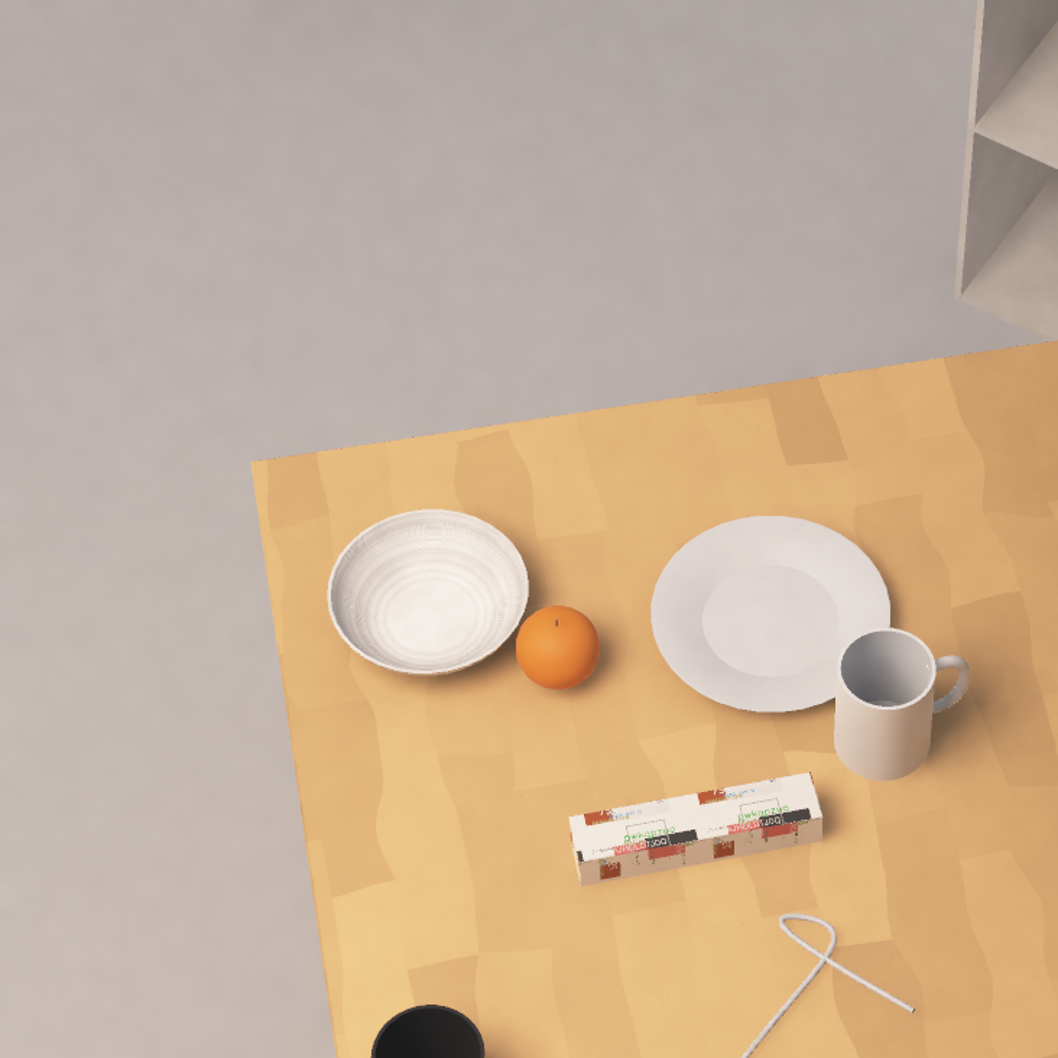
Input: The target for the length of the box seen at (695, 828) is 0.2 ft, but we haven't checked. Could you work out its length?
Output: It's 0.7 ft long.
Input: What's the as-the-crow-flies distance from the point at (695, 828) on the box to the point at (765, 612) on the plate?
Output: approx 0.8 ft
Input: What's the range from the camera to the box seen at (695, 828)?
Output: It's roughly 9.6 ft from the lens.
